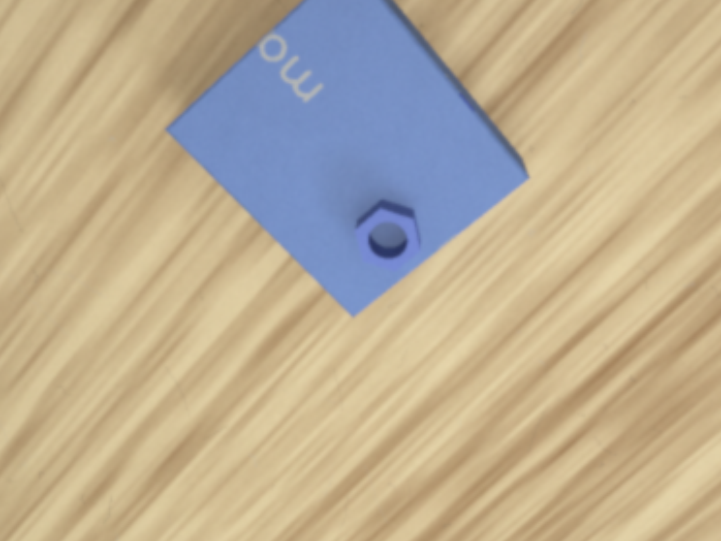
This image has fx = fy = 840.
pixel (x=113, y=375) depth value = 29 cm.
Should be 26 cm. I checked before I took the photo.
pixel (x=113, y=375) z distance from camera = 26 cm.
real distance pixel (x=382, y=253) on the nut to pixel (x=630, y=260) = 8 cm.
